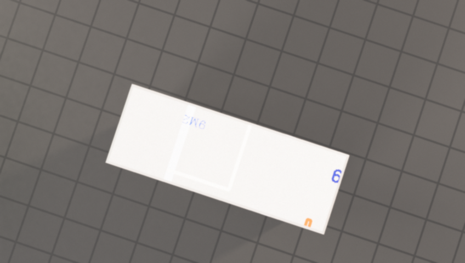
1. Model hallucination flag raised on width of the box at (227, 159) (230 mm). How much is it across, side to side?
That'd be about 25 mm.
